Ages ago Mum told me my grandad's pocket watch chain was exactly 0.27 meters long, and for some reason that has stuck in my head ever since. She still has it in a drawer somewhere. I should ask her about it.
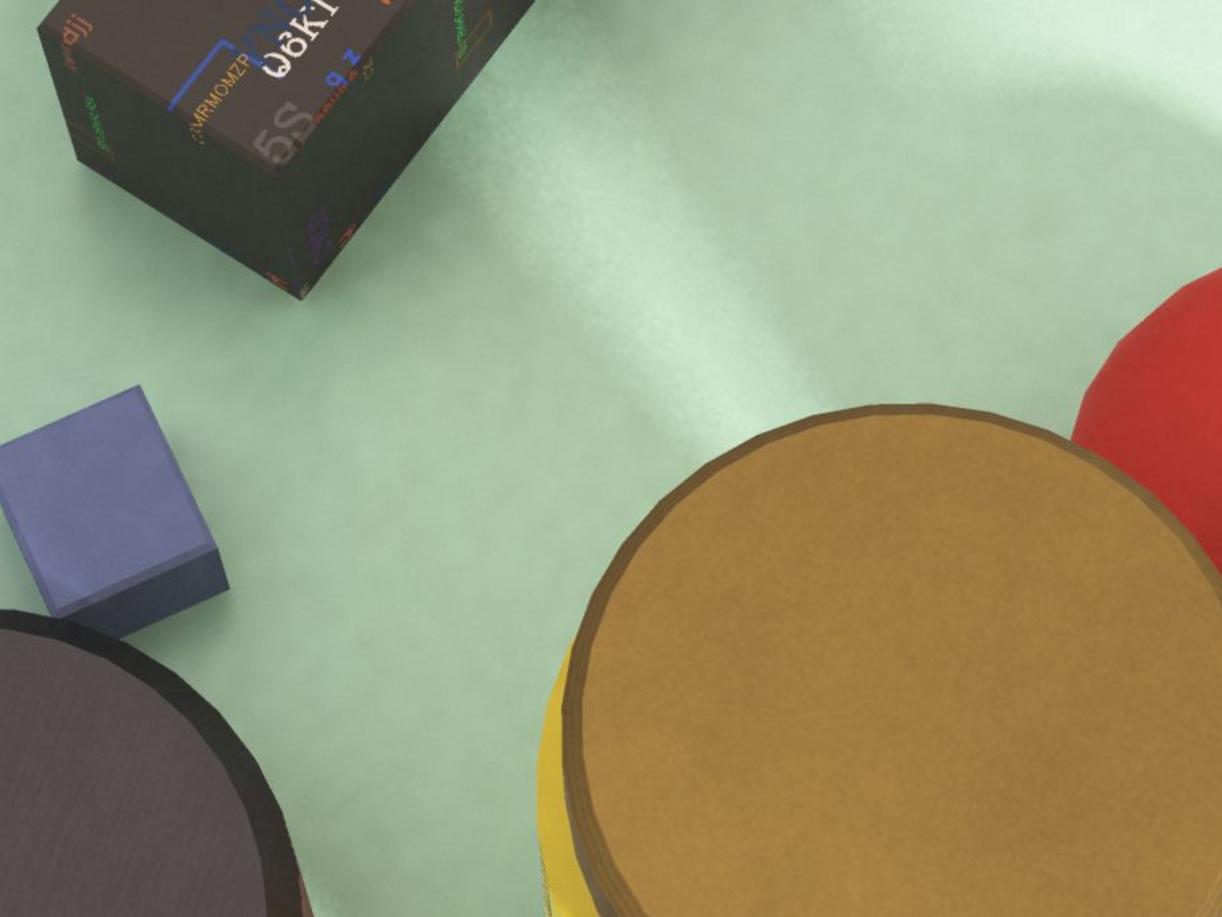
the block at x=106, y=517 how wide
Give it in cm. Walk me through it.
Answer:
Depth: about 50.3 cm
Opposite edges: (25, 557), (186, 485)
Size in the image = sqrt((186 - 25)^2 + (557 - 485)^2) = 176 px
Focal length: about 3910 px
Real size = depth * size in the image / focal length = 50.3 * 176 / 3910 = 2.3 cm
